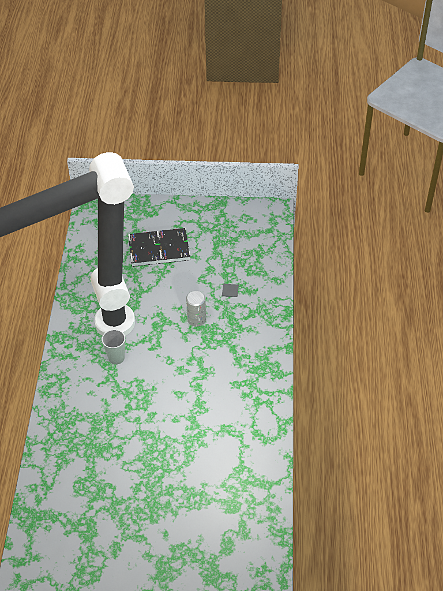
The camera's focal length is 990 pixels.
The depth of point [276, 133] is 5 m.
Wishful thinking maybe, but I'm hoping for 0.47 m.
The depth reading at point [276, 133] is 5 m.
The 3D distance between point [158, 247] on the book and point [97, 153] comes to 1.41 m.
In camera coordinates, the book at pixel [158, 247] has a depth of 3.66 m.
